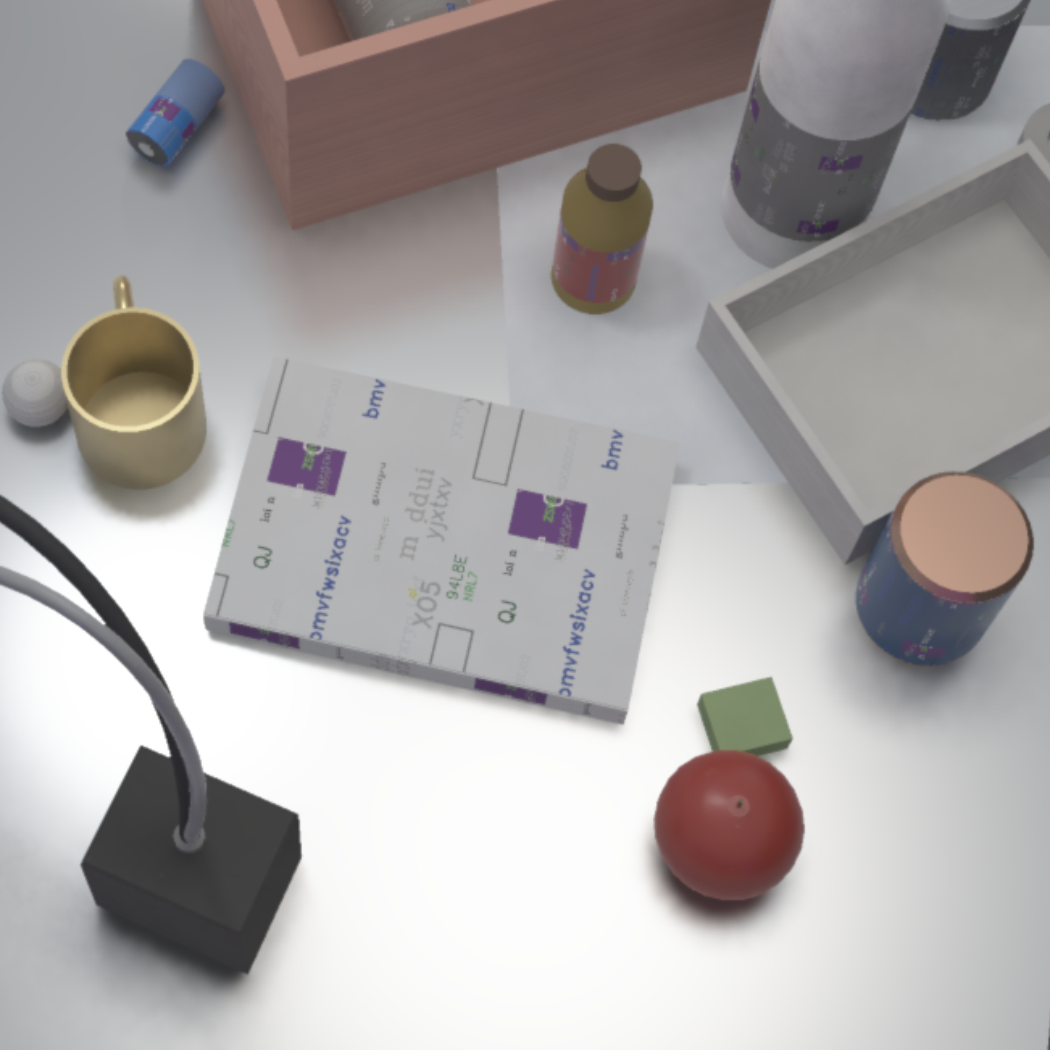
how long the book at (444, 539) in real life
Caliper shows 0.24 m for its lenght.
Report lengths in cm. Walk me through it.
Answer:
Actual size ≈ 24.0 cm (as stated)
Answer: 24.0 cm
